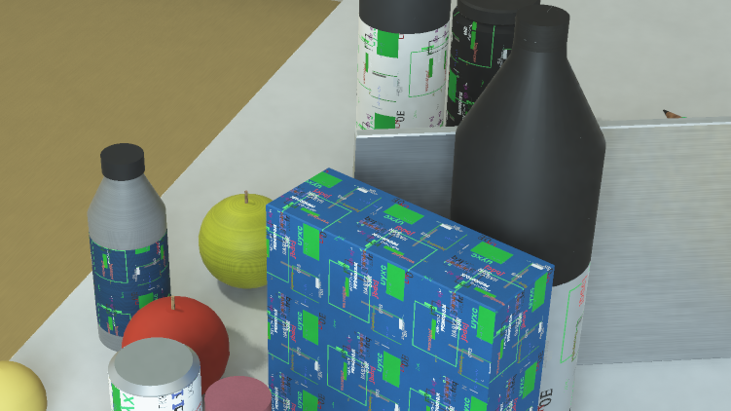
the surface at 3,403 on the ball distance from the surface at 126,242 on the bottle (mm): 142
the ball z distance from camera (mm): 912
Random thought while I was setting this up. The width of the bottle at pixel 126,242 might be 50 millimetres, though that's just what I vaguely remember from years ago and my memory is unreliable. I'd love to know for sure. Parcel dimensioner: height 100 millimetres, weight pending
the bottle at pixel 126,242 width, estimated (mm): 54
